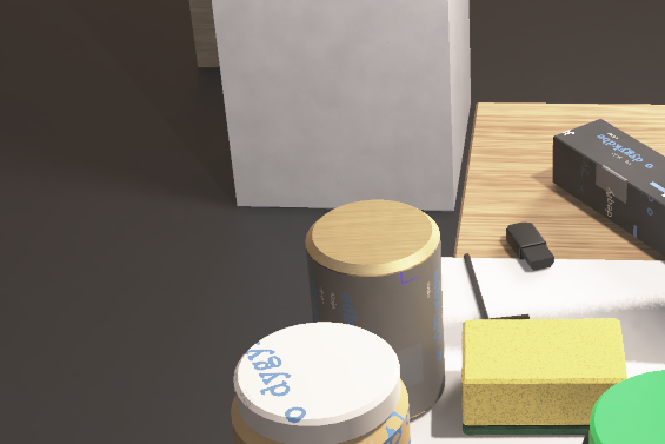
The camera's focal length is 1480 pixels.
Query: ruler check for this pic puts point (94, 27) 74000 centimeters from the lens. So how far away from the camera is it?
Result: It looks closer to 296 centimeters, so I'd double-check that 74000 centimeters.
